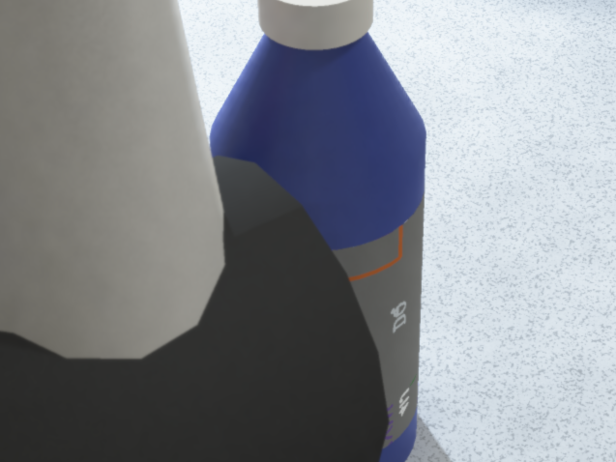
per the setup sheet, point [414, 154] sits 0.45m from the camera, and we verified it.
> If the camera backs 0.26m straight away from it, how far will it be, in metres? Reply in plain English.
Going by the figure you gave, it's 0.71m.
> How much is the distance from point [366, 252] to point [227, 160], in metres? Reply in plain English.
The vector from point [366, 252] to point [227, 160] has a length of 0.16m.
